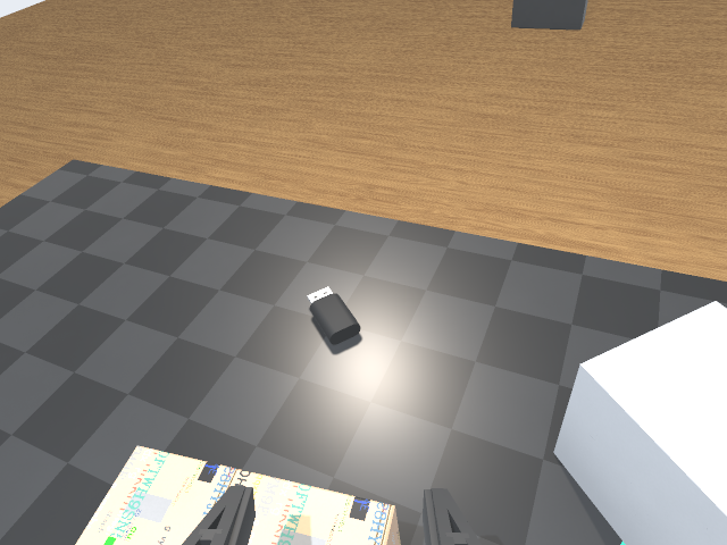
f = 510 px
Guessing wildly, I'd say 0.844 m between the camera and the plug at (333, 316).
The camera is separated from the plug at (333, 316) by 0.285 m.
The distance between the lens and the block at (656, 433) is 0.16 m.
